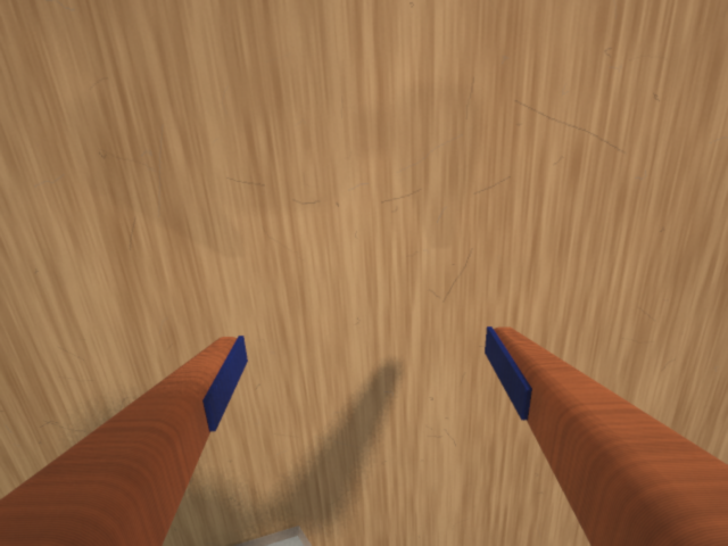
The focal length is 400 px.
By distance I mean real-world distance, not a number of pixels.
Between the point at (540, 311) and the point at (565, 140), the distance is 66 mm.
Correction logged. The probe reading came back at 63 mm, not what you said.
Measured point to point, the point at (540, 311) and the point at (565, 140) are 63 mm apart.
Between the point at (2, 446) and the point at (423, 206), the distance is 203 mm.
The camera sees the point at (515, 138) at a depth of 131 mm.
